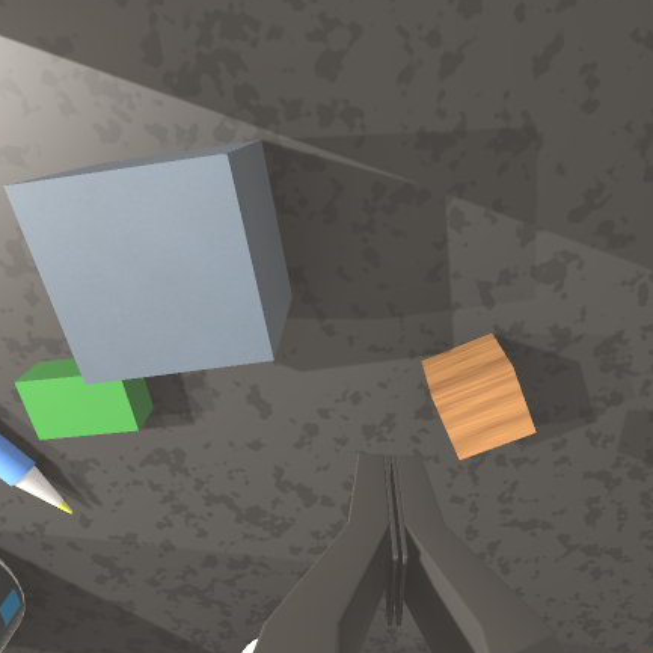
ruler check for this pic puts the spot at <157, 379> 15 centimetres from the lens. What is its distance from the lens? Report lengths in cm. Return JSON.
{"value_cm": 15}
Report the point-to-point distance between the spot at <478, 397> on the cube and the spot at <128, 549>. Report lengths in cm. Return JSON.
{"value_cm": 13}
